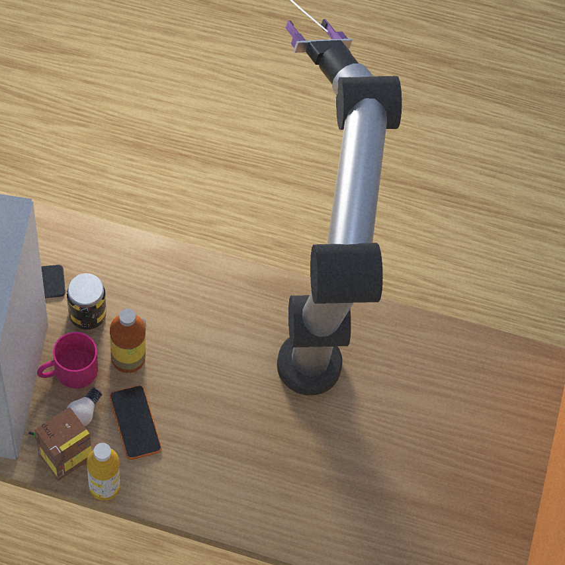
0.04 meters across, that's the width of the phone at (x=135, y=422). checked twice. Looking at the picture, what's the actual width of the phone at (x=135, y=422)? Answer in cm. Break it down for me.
Actual size: about 4.0 cm, as given
So the width is 4.0 cm.
